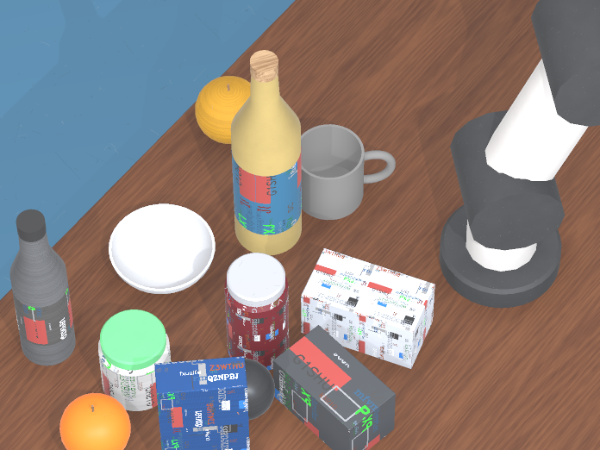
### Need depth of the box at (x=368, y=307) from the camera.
The camera is 9.6 ft from the box at (x=368, y=307).

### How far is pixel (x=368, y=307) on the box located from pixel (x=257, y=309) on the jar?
Somewhere around 0.4 ft.

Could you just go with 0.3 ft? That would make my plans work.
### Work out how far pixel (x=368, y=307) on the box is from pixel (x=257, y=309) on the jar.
I'd say 0.4 ft.

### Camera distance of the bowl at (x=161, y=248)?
Close to 10.1 ft.

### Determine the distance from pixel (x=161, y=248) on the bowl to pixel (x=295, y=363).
0.9 ft

